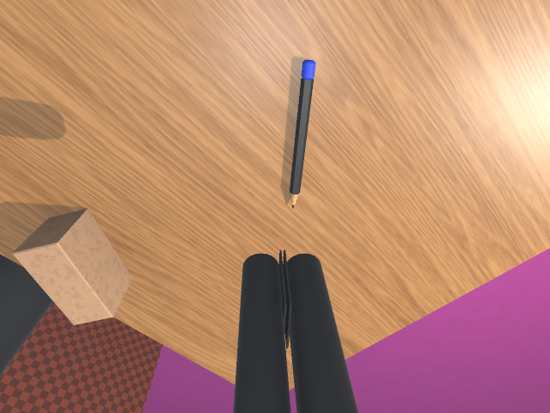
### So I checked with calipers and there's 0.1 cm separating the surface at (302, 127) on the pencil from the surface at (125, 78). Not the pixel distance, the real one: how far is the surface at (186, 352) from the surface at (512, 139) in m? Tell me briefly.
Approximately 0.309 m.

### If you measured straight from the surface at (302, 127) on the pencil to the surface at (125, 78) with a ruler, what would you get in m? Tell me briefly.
About 0.102 m, going by the photo. Is 0.1 cm a typo?

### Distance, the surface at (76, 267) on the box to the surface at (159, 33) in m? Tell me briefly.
Straight line: 0.143 m.

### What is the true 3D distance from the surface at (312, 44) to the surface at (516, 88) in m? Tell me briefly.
roughly 0.122 m

